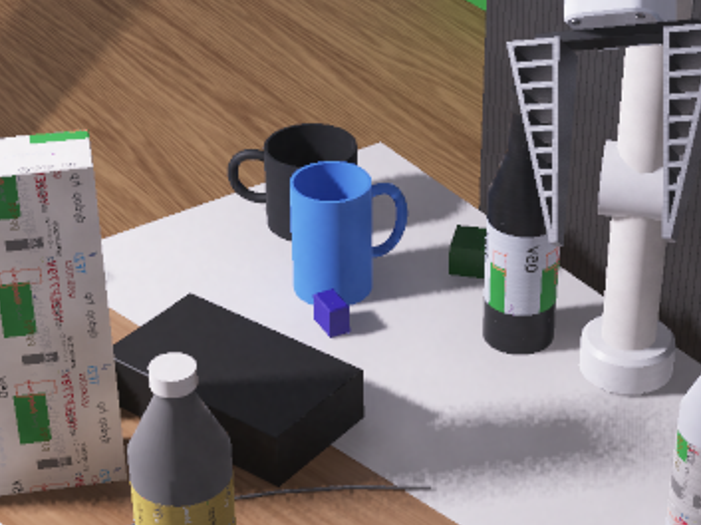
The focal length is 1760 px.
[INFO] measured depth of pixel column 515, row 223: 55 in.
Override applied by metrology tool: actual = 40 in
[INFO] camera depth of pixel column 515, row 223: 40 in.
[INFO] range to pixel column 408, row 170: 49 in.
